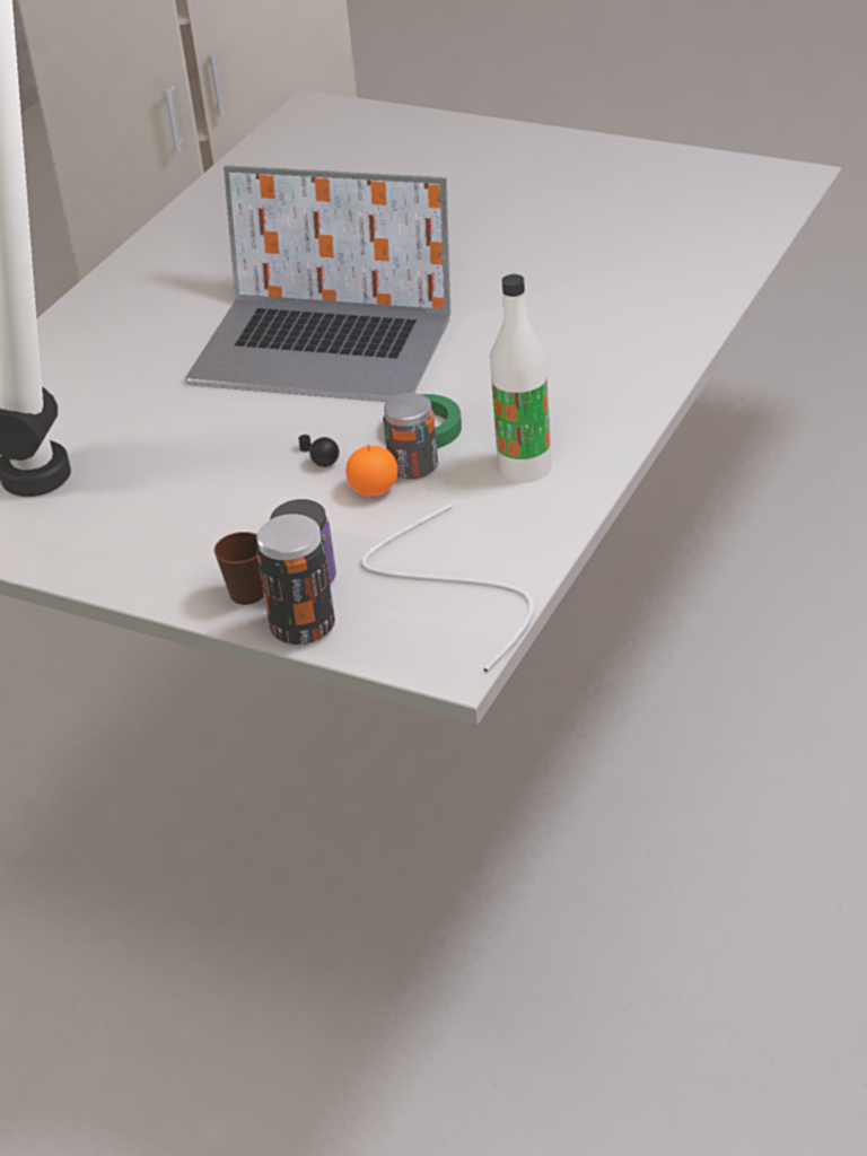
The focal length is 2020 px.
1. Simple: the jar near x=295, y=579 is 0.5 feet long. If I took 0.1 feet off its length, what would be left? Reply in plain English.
Going by the figure you gave, it's 0.4 feet.
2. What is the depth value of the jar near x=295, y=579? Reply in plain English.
The camera is separated from the jar near x=295, y=579 by 7.4 feet.
